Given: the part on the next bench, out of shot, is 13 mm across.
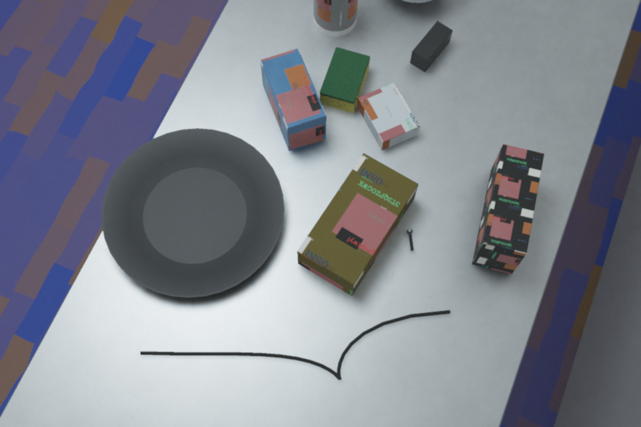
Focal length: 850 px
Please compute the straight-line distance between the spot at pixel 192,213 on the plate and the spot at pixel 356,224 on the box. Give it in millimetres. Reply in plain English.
Straight-line distance, the spot at pixel 192,213 on the plate to the spot at pixel 356,224 on the box: 247 mm.
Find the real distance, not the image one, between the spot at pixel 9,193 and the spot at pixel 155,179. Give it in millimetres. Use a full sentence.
As the crow flies, the spot at pixel 9,193 to the spot at pixel 155,179 is 881 mm.
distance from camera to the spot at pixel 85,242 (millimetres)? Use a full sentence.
The distance between the lens and the spot at pixel 85,242 is 1952 mm.
